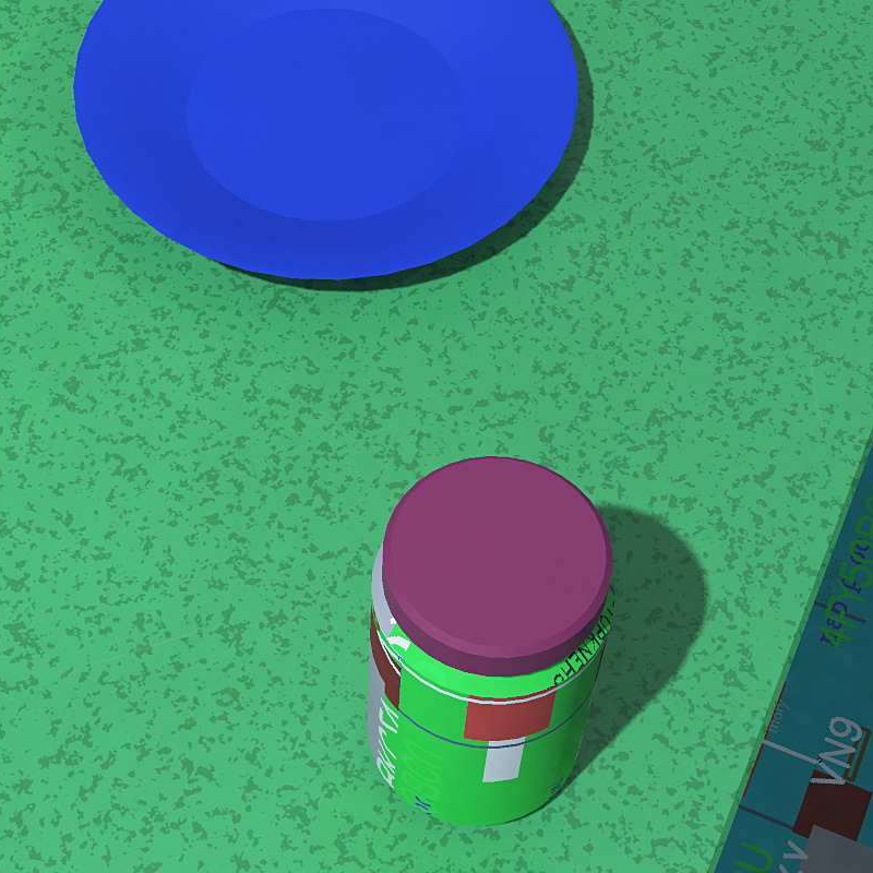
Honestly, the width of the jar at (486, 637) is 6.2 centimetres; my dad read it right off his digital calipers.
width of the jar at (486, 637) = 6.2 centimetres
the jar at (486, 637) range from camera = 51.6 centimetres
